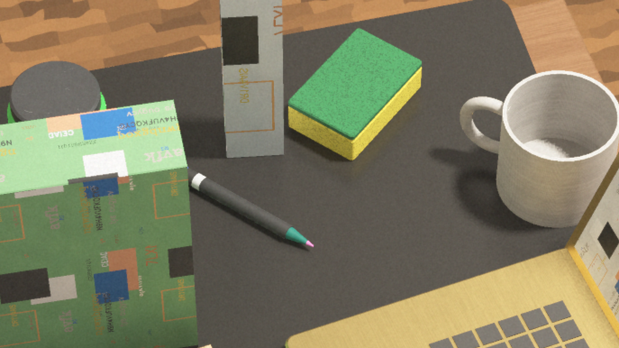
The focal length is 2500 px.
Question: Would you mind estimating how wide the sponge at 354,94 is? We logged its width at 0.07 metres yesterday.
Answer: 0.07 metres.

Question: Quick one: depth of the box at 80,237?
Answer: 1.74 metres.

